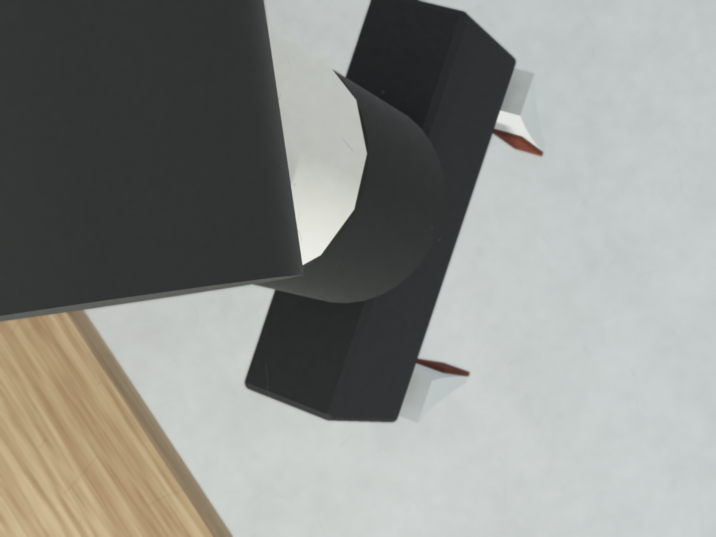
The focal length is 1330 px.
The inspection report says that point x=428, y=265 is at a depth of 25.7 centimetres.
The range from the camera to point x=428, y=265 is 25.7 centimetres.
